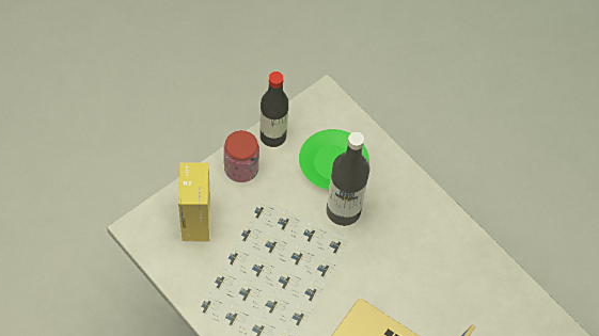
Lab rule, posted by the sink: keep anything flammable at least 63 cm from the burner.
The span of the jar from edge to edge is 7 cm.
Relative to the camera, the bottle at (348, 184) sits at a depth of 229 cm.
